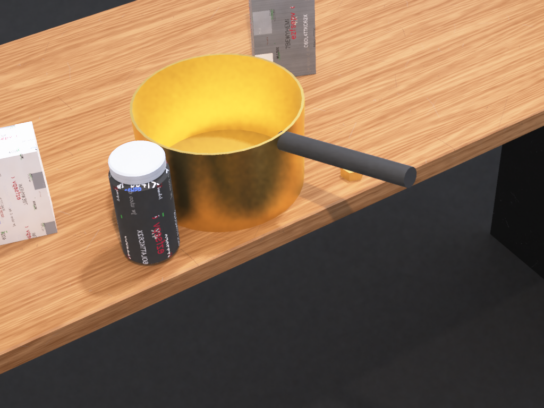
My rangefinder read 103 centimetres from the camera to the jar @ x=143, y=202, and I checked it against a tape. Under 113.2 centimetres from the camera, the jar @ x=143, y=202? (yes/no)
Yes
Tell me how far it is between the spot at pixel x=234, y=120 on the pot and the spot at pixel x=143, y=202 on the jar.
Around 26.7 centimetres
